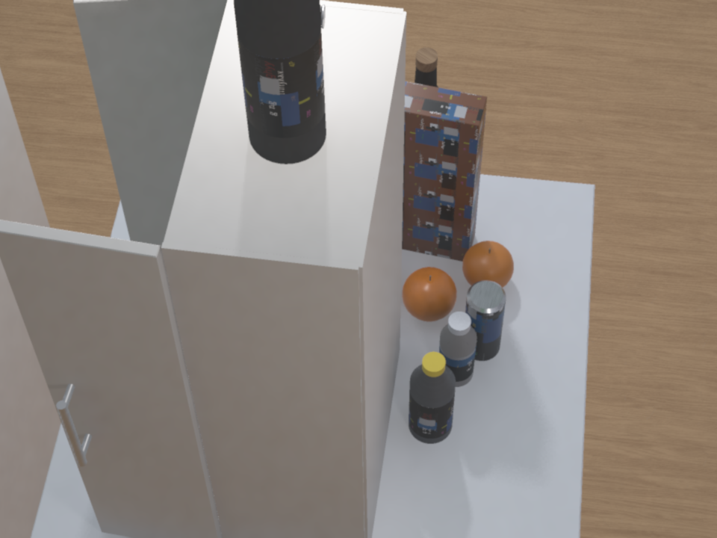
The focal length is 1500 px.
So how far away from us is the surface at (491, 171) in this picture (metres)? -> 3.13
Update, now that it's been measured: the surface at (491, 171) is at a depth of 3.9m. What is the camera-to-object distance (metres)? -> 3.9
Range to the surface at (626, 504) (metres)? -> 3.36
